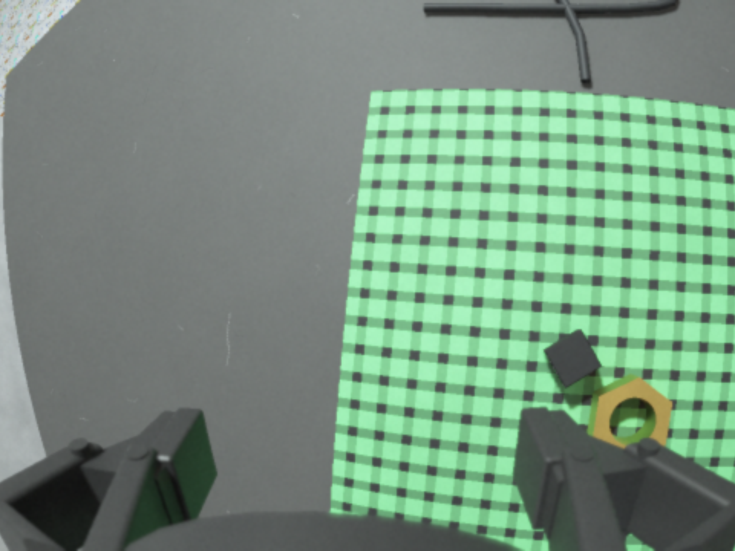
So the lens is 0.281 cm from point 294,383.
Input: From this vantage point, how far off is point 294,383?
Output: About 0.281 m, going by the photo. Is 0.281 cm a typo?
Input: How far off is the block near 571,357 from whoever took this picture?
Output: I'd say 0.213 m.
